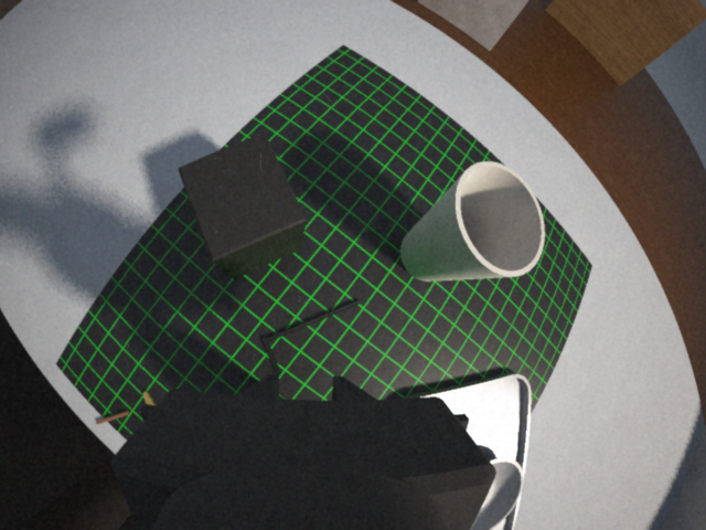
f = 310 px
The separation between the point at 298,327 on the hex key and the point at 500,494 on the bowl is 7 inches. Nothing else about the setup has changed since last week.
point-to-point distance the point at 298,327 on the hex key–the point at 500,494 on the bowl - 7 inches.
